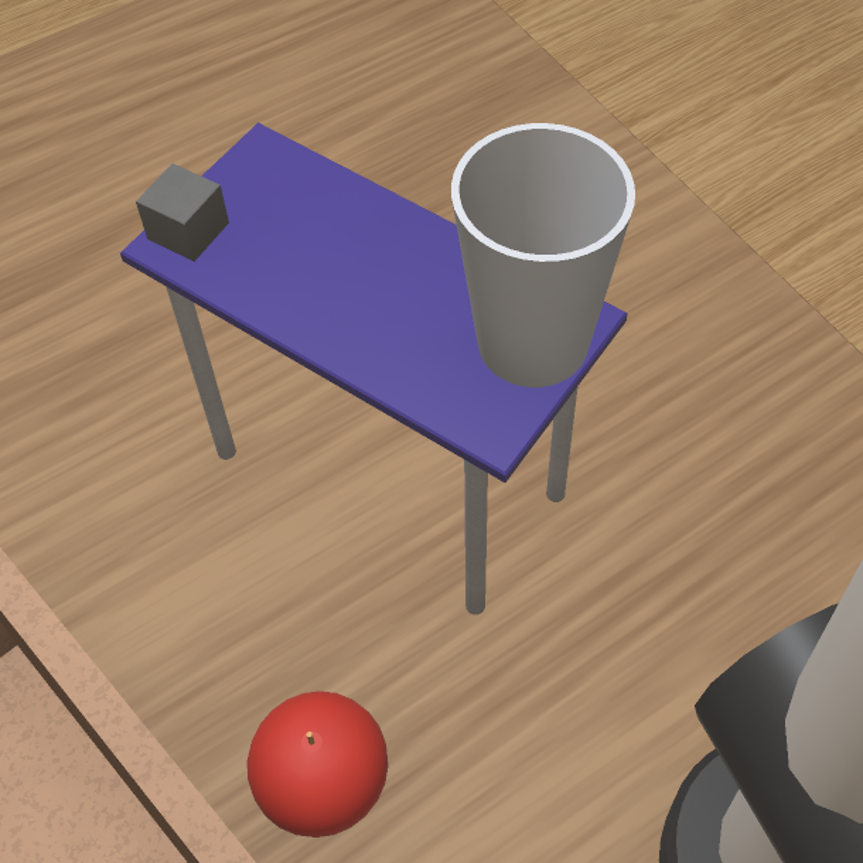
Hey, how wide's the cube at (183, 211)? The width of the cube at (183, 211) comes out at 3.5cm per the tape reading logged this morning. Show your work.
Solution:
Actual size = 3.5 cm (your figure)
There's nothing to calculate: the width is 3.5 cm.
